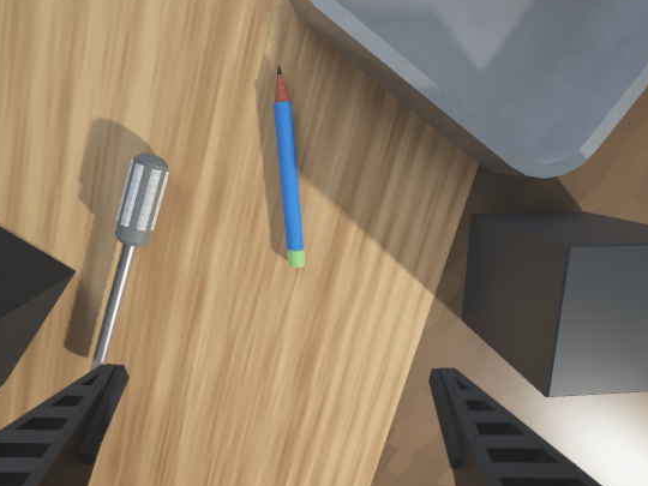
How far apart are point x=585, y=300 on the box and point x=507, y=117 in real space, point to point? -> roughly 0.106 m
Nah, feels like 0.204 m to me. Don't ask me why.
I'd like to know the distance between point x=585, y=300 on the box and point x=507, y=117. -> roughly 0.106 m
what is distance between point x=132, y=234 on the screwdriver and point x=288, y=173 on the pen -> roughly 0.081 m
